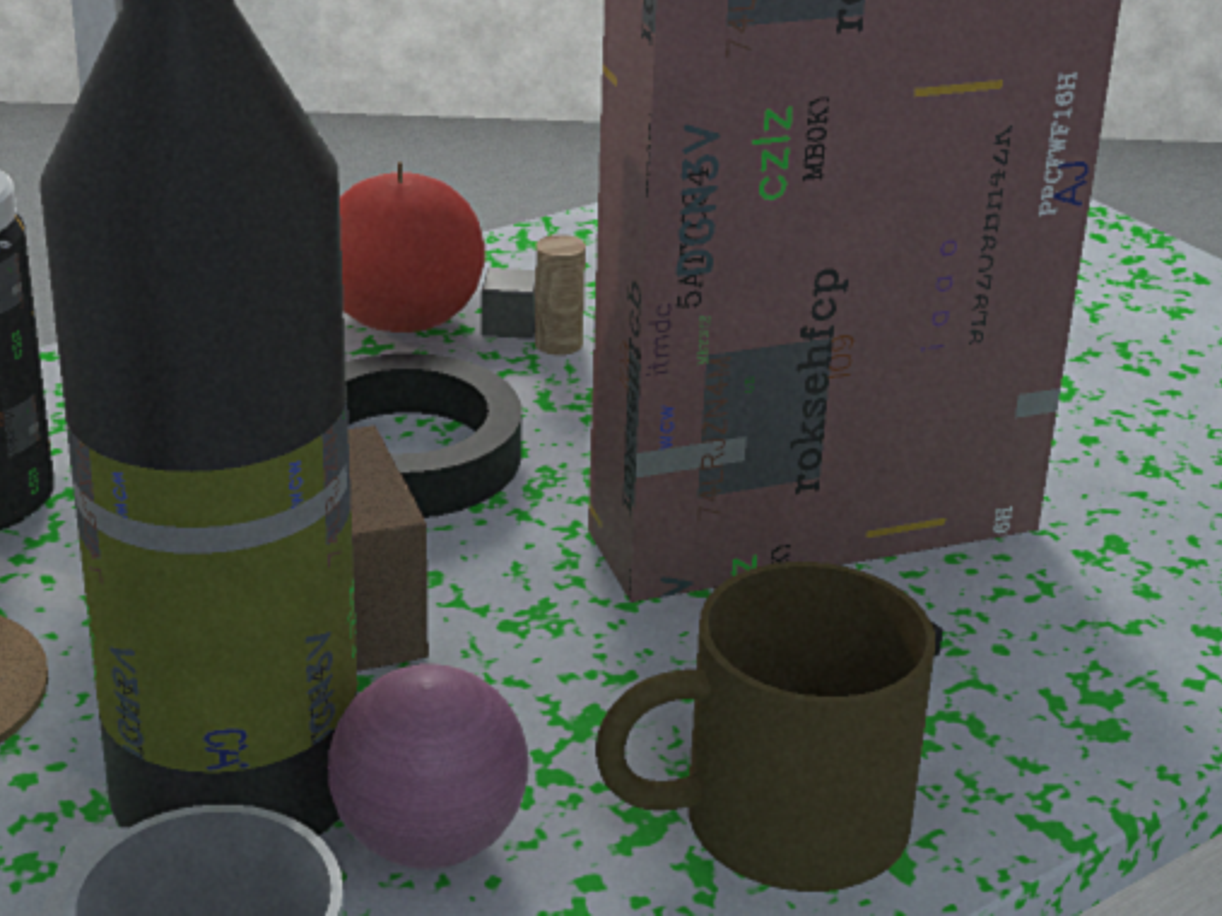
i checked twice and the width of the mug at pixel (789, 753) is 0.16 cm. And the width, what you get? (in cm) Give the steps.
0.16 cm can't be right, so I'll go by the picture.
Distance from the camera ≈ 66.1 cm
Edges: (696, 653), (915, 794)
Span in the image = √((915 - 696)² + (794 - 653)²) = 260 px
Focal length ≈ 2000 px
True span = distance from the camera × span in the image / focal length = 66.1 × 260 / 2000 = 8.6 cm
